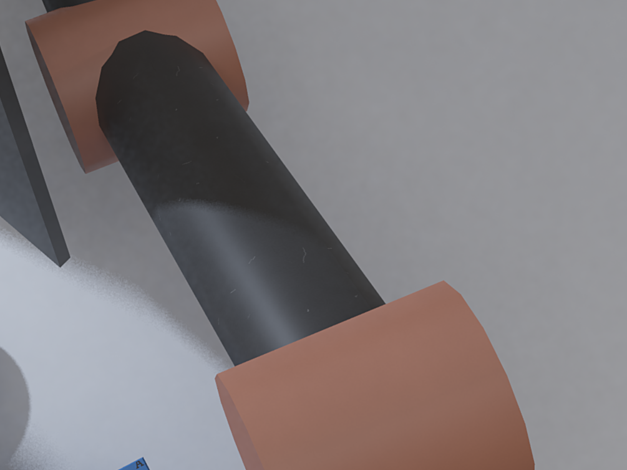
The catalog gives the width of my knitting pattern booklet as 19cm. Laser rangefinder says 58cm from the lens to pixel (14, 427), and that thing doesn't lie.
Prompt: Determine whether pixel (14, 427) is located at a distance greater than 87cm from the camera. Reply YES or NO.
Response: NO

